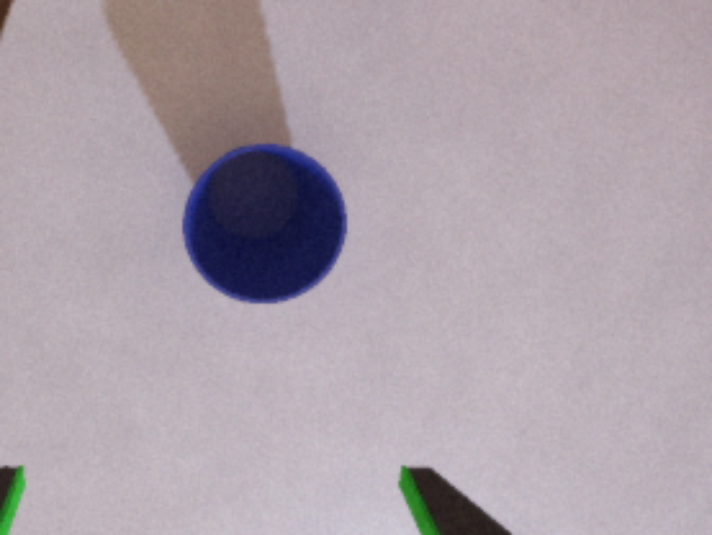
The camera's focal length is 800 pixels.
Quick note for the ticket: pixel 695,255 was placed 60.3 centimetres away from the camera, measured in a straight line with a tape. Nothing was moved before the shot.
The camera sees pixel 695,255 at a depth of 60.3 centimetres.
